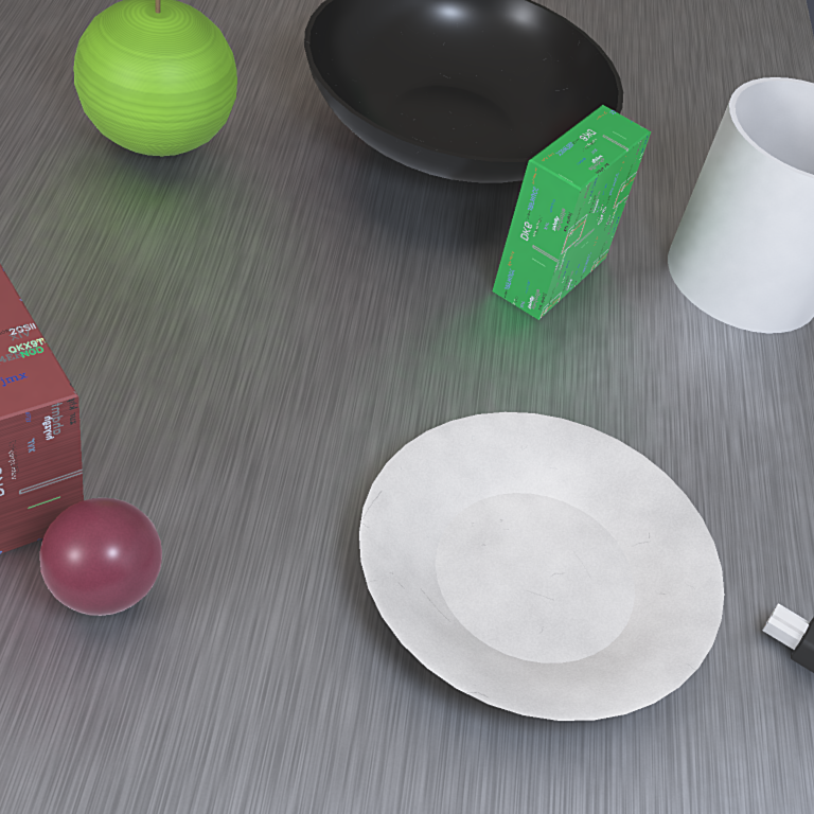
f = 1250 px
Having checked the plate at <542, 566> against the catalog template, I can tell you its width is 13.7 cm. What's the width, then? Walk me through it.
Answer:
Real span = 13.7 cm (your figure)
There's nothing to calculate: the width is 13.7 cm.
